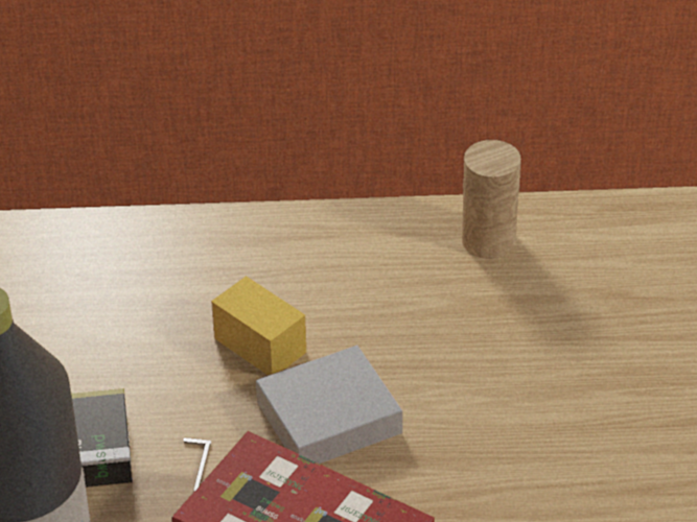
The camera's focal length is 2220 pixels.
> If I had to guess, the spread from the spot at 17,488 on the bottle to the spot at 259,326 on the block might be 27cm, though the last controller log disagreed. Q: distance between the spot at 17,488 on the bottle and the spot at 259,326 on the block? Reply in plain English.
Measured in 3D, the distance from the spot at 17,488 on the bottle to the spot at 259,326 on the block is 35cm.
